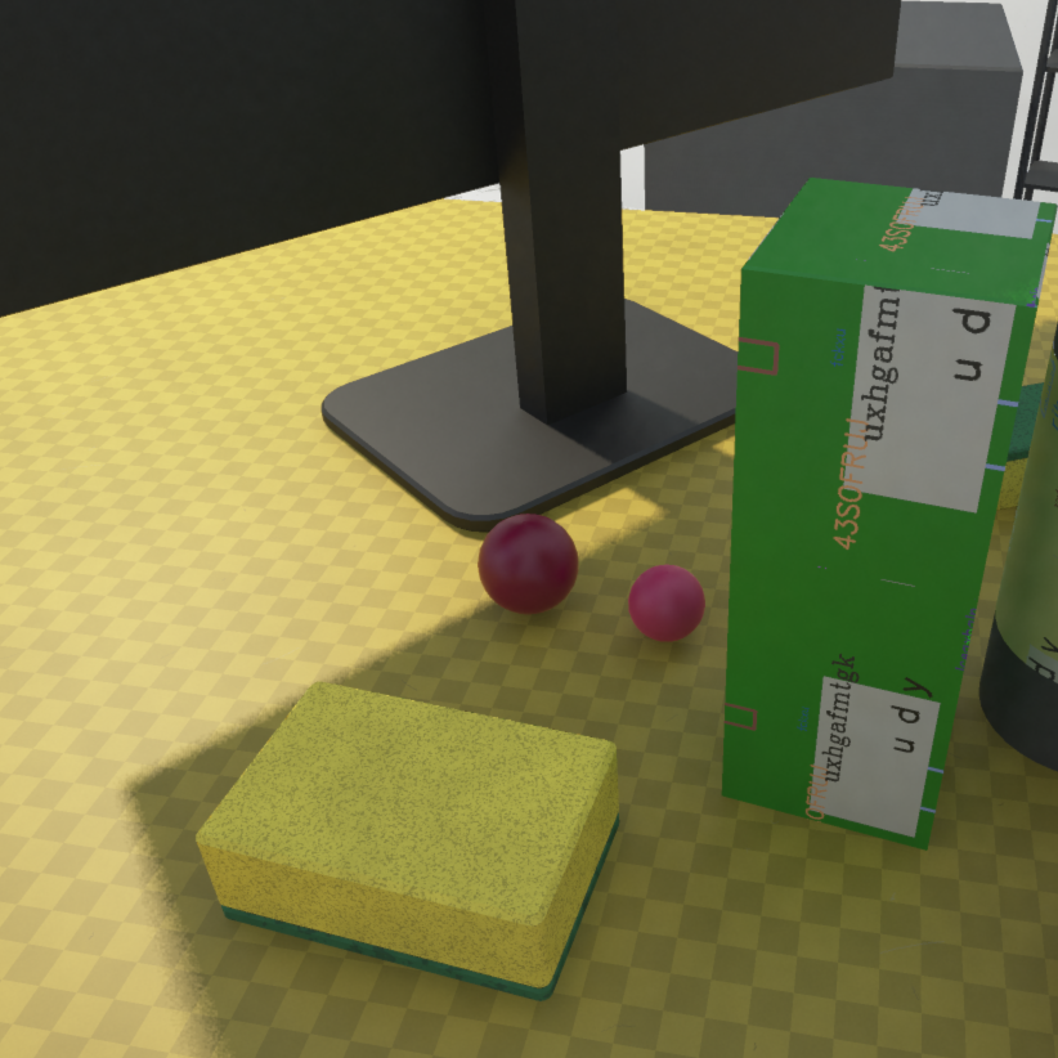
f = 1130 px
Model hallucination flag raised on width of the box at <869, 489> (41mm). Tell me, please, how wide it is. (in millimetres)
approx. 72mm
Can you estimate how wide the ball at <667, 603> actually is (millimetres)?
approx. 31mm
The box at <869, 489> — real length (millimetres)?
approx. 210mm
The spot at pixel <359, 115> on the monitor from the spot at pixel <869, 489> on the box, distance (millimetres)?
approx. 302mm
